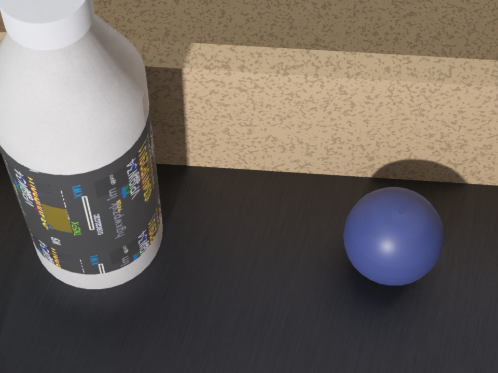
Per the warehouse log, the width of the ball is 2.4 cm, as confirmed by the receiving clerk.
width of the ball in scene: 2.4 cm
